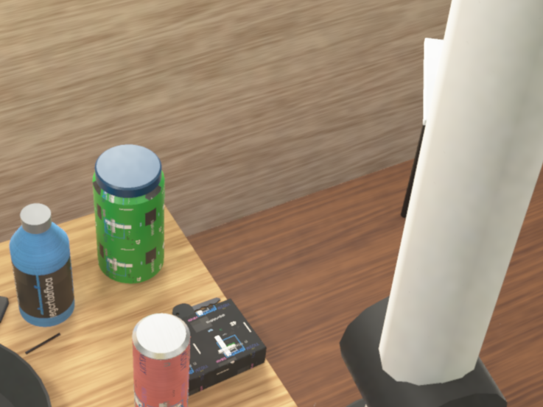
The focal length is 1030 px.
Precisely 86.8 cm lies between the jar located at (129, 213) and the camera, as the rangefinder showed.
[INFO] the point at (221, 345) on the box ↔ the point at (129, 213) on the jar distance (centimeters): 13.7
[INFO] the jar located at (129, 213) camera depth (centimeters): 86.8
